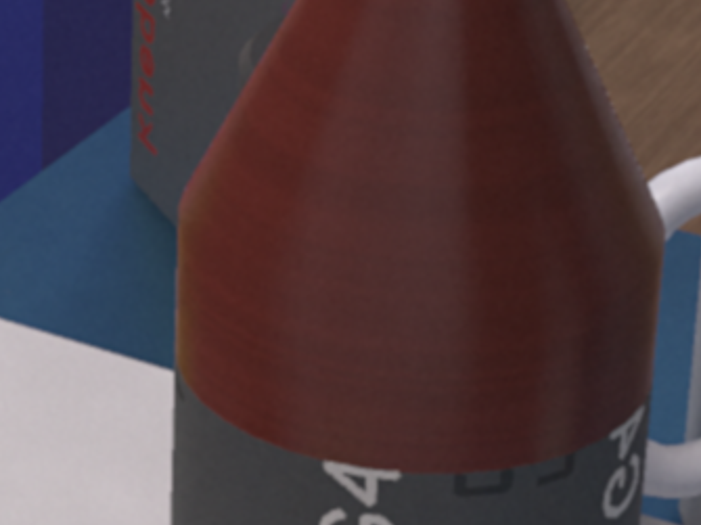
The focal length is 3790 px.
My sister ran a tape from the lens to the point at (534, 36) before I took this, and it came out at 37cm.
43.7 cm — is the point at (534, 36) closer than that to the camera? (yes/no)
Yes.
